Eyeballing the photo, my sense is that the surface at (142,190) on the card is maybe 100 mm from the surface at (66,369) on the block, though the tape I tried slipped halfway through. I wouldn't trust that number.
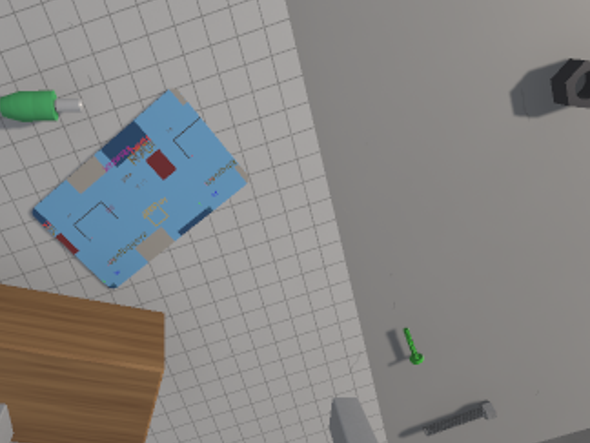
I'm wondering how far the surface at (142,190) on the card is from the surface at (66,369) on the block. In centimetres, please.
8.3 centimetres.
